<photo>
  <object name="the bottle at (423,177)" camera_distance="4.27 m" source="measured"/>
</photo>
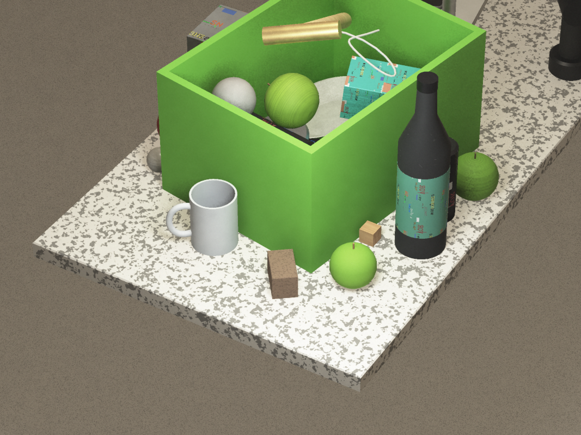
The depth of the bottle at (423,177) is 4.27 m.
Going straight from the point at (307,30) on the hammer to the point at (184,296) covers 0.58 m.
